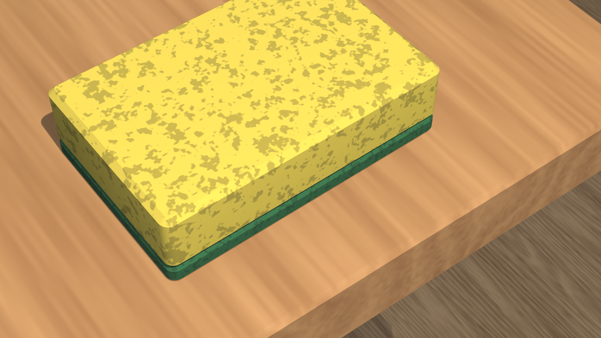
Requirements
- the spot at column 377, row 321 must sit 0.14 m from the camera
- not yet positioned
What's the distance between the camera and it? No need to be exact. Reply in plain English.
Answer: The camera sees the spot at column 377, row 321 at a depth of 1.27 m.
